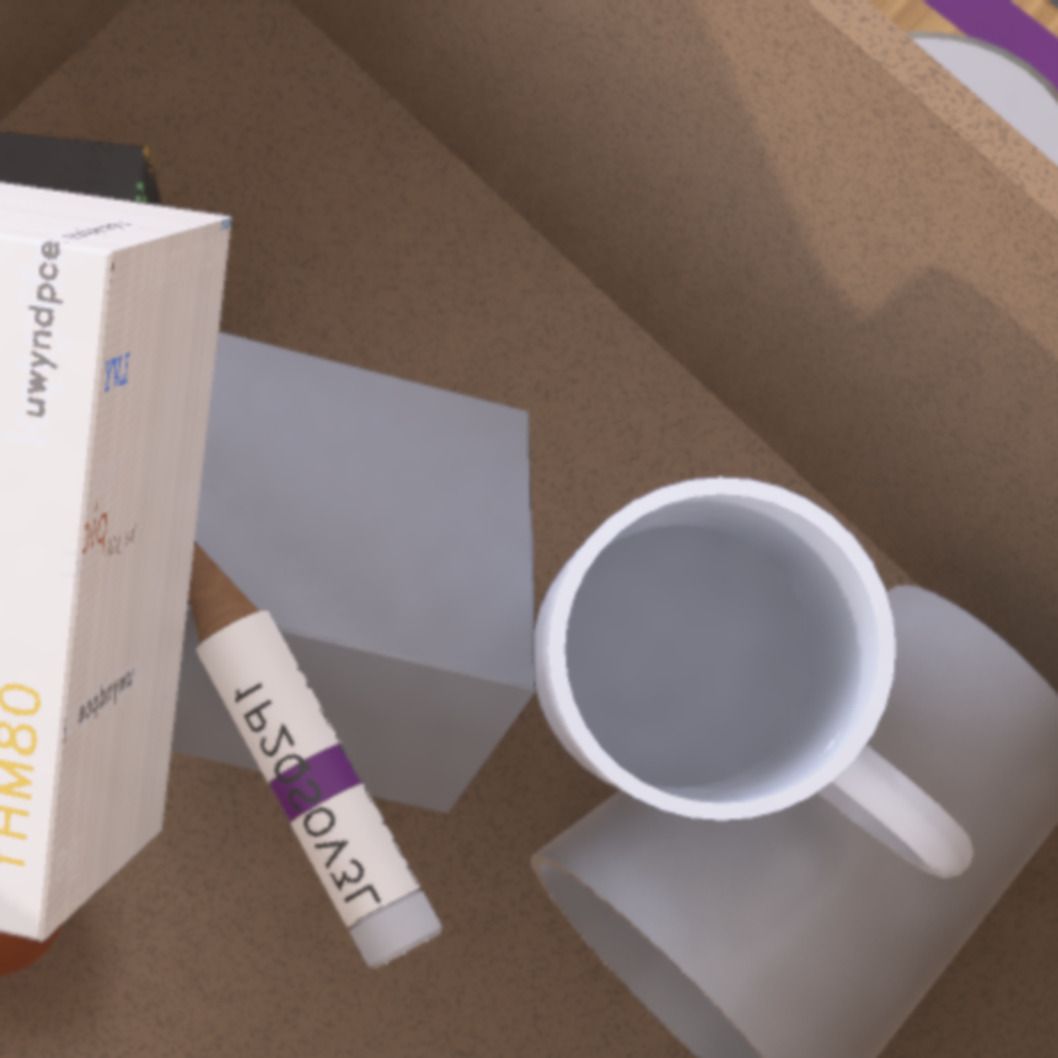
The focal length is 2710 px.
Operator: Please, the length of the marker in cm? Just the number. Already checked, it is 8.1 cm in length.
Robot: 8.1
